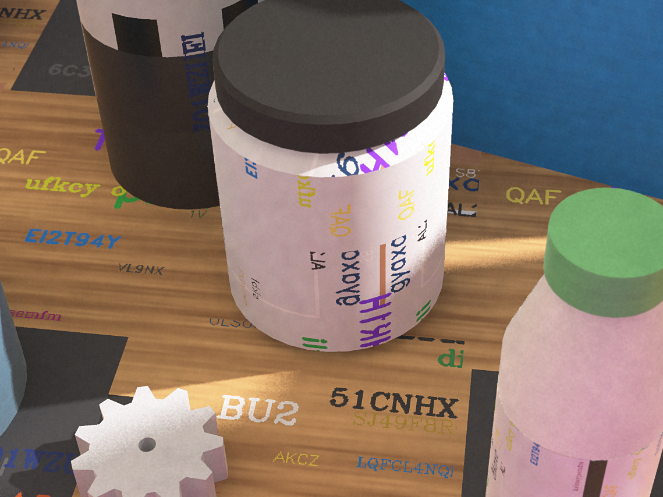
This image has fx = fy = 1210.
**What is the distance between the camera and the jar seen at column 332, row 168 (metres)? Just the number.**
0.373

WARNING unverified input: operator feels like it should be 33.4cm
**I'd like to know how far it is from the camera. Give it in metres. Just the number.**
0.373

